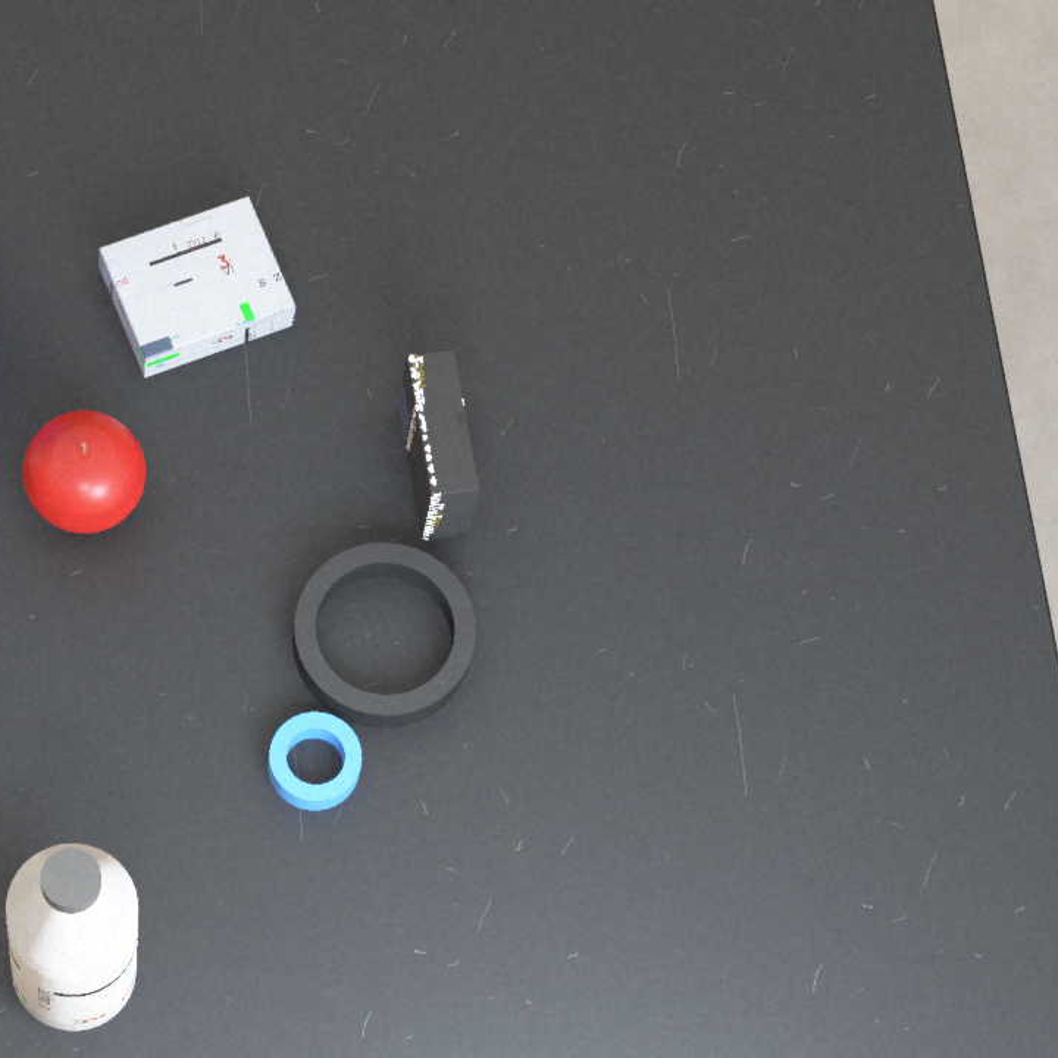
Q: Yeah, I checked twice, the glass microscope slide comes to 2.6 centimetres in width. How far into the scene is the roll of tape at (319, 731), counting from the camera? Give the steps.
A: Real span ≈ 4.9 cm
Edge pixels: (269, 761), (360, 761)
Apparent span = 360 − 269 = 91 px
Focal length ≈ 4070 px
Distance from the camera = focal length × real span ÷ apparent span = 4070 × 4.9 ÷ 91 = 219.2 cm
